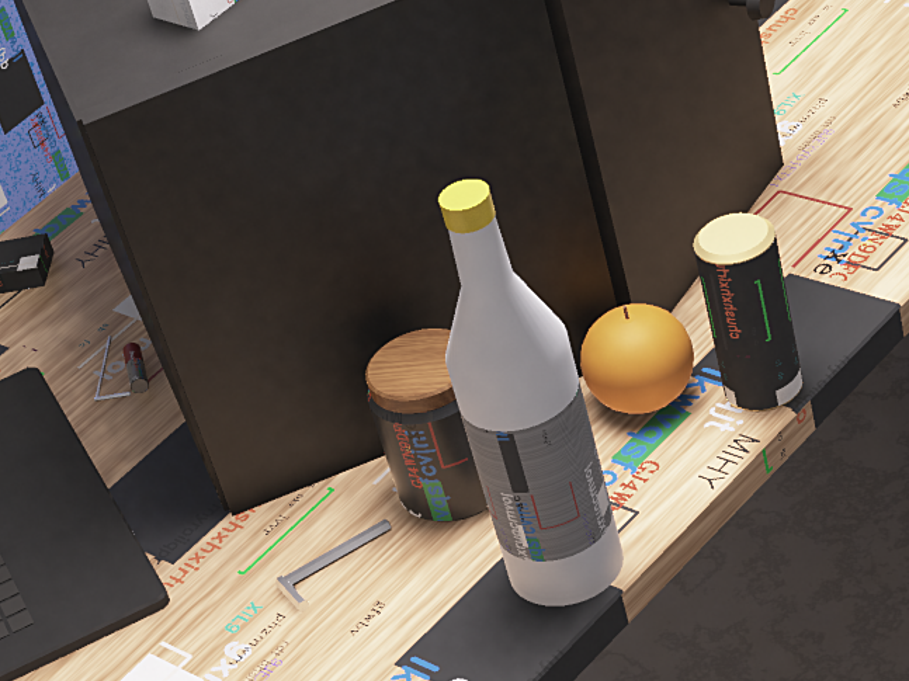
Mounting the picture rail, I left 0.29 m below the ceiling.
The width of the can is 0.05 m.
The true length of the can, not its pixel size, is 0.14 m.
